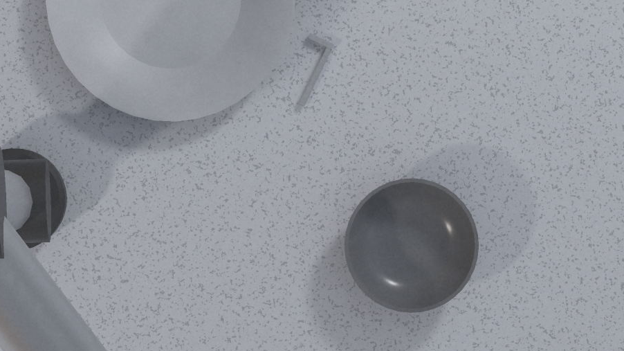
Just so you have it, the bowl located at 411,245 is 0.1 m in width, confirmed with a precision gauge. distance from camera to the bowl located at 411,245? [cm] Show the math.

True span ≈ 10.0 cm (from the question)
Edge pixels: (364, 198), (458, 292)
Span in the image = sqrt((458 - 364)^2 + (292 - 198)^2) = 133 px
Focal length ≈ 2180 px
Distance = focal length * true span / span in the image = 2180 * 10.0 / 133 = 163.9 cm
